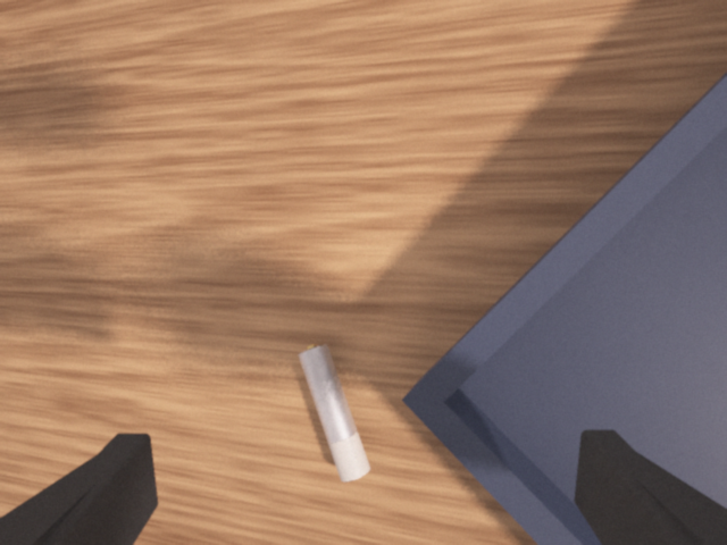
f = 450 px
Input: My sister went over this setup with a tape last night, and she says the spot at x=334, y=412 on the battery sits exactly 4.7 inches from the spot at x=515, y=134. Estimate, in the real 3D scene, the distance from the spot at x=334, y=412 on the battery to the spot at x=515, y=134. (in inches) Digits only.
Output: 4.7
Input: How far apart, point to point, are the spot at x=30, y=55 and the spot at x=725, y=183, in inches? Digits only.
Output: 12
